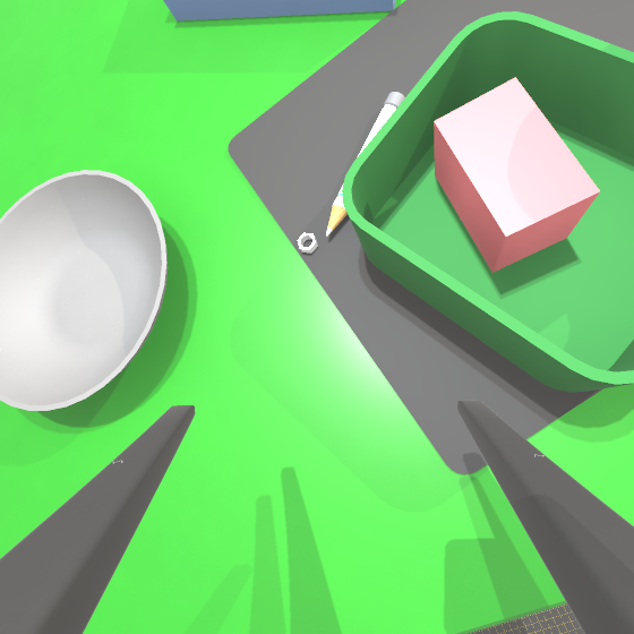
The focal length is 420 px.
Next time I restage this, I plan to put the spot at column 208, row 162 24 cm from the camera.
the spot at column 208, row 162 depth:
27.2 cm
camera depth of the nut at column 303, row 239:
23.6 cm
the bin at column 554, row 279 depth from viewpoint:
19.5 cm
